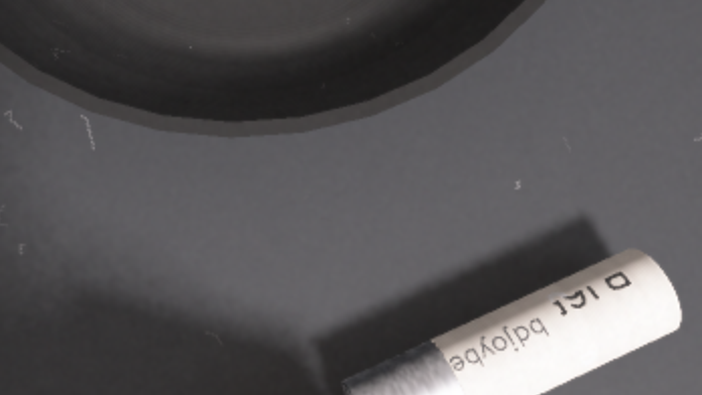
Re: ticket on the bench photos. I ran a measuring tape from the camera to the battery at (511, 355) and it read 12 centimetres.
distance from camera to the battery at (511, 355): 12 centimetres
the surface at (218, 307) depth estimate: 13 centimetres
